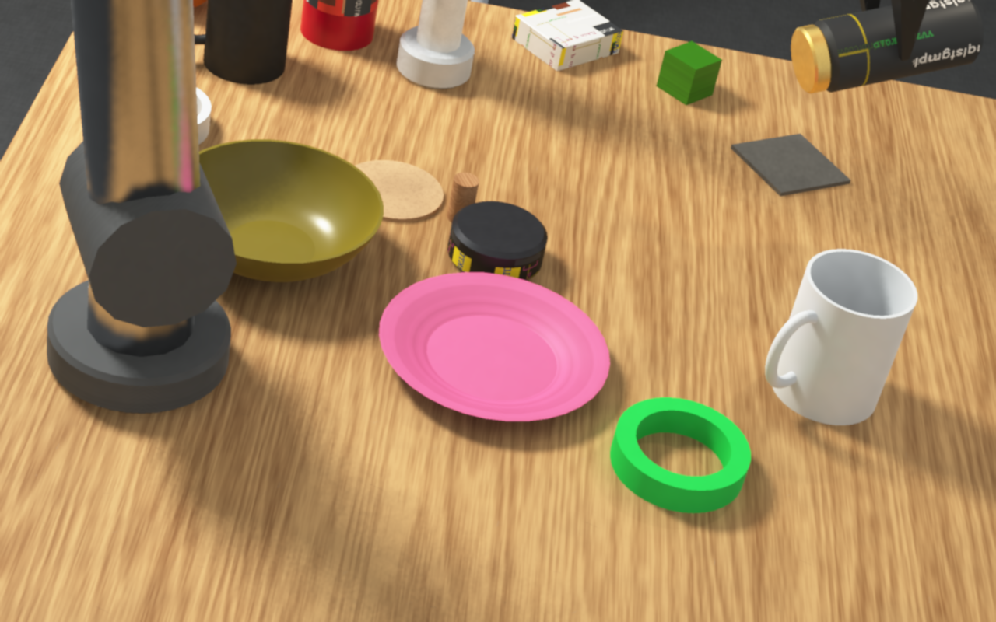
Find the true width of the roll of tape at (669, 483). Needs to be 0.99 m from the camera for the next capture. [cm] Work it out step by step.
Distance ≈ 138.8 cm
Edges: (615, 433), (744, 476)
Span in the image = √((744 − 615)² + (476 − 433)²) = 136 px
Focal length ≈ 1800 px
True span = distance × span in the image / focal length = 138.8 × 136 / 1800 = 10.5 cm
